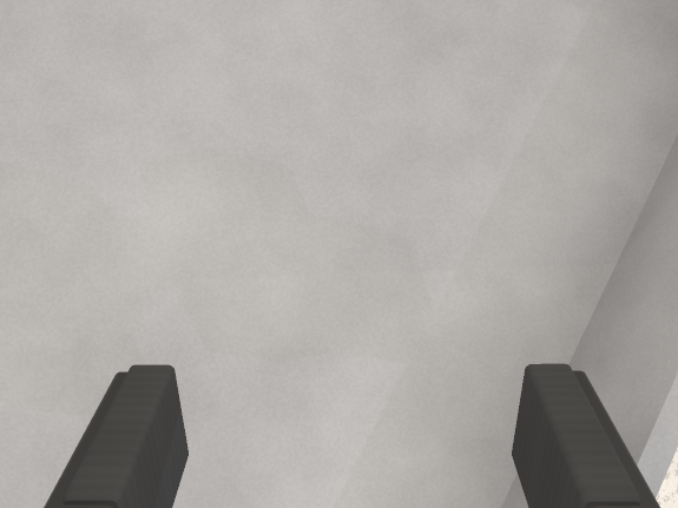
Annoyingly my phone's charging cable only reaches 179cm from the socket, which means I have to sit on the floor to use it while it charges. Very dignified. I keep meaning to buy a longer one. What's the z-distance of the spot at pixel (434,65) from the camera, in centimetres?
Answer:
around 16.9 cm
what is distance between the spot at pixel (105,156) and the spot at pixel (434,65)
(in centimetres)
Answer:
around 9.2 cm
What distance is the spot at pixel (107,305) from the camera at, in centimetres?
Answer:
around 14.9 cm
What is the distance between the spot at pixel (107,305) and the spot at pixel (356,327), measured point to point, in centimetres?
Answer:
around 6.3 cm
